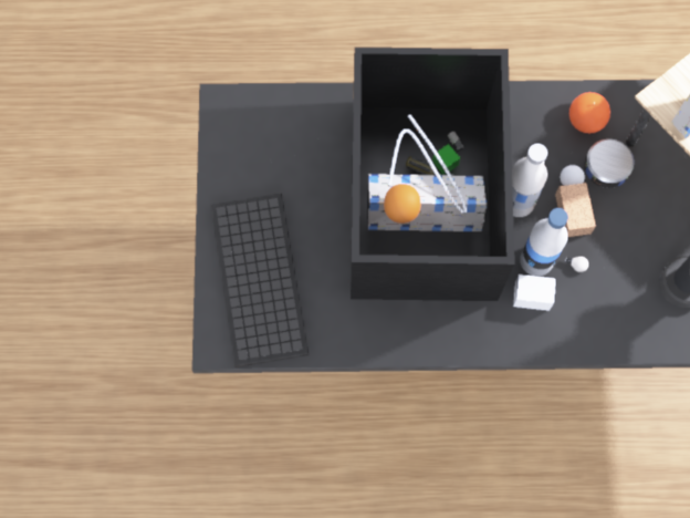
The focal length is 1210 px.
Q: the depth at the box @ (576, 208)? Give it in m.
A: 2.14
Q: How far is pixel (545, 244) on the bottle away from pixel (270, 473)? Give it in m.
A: 1.08
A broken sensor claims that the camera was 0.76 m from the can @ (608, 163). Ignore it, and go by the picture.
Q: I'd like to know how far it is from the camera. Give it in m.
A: 2.18
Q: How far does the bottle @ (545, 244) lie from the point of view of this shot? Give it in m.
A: 2
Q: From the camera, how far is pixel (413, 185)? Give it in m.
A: 2.06
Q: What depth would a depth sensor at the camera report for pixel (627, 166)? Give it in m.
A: 2.18
